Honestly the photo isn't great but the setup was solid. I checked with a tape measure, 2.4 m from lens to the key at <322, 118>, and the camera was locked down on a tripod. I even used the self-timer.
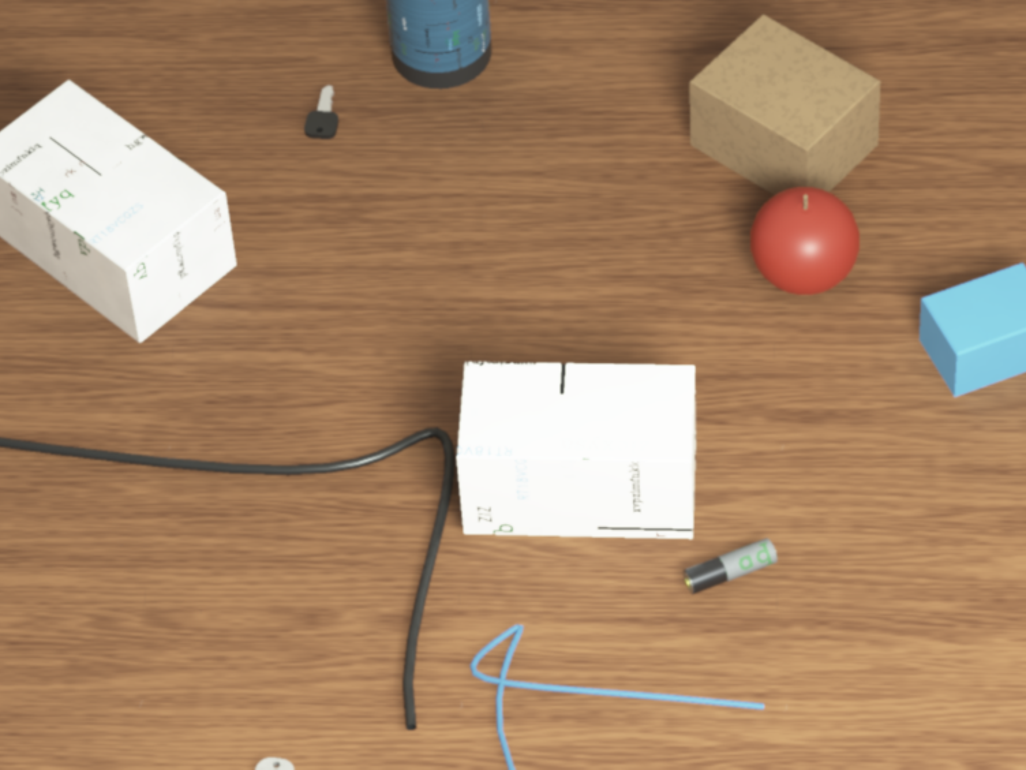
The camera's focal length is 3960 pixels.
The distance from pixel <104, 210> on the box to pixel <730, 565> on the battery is 0.4 m.
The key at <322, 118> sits 2.4 m from the camera.
